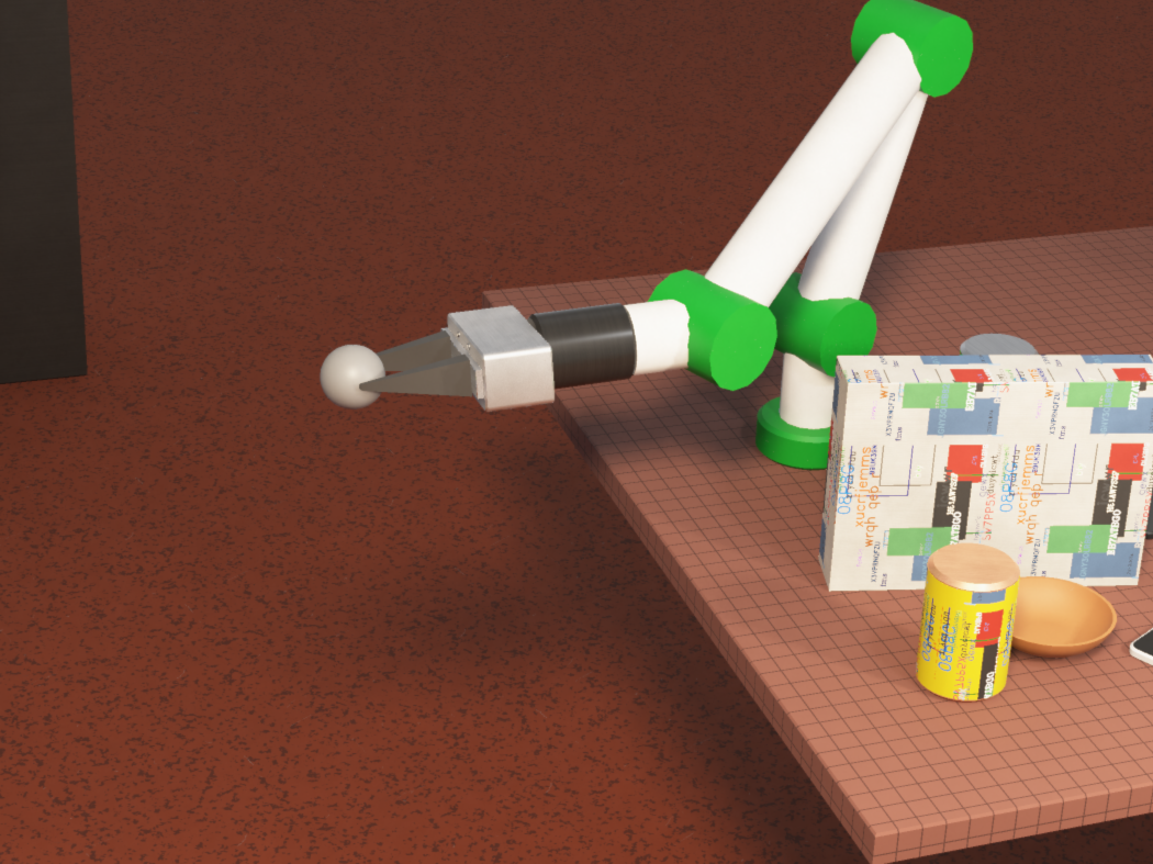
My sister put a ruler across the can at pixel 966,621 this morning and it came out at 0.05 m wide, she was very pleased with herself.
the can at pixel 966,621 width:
0.05 m.
